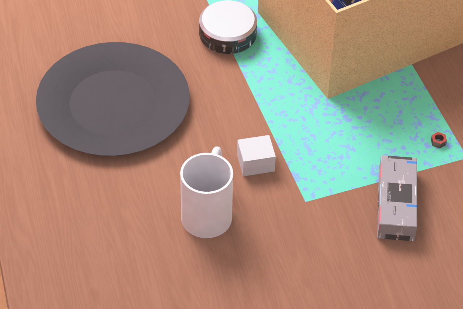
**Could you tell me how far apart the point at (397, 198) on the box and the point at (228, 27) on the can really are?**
0.38 meters

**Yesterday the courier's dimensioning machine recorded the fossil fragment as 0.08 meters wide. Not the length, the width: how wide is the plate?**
0.22 meters

